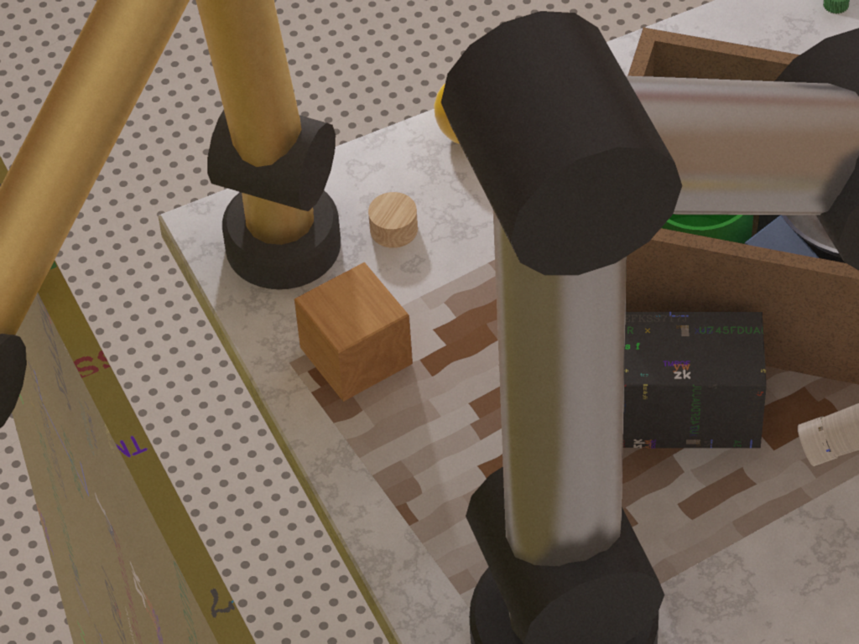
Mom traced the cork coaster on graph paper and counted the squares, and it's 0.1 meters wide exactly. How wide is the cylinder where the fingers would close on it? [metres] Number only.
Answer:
0.04
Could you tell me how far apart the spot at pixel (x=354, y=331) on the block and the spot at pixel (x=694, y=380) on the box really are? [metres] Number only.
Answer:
0.25
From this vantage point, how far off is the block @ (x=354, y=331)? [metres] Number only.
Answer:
2.01
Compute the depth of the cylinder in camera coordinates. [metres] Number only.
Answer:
2.12
